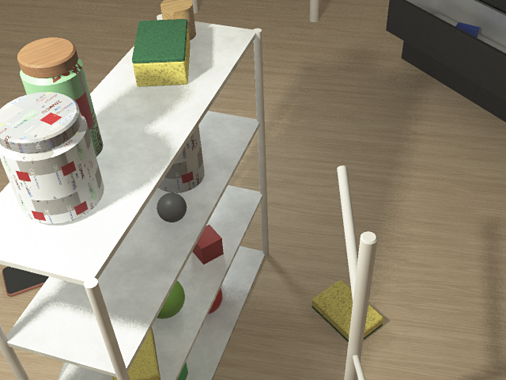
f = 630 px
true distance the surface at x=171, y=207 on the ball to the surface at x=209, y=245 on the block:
177 mm
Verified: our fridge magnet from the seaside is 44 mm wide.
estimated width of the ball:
38 mm
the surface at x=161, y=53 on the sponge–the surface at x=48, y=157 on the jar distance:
267 mm
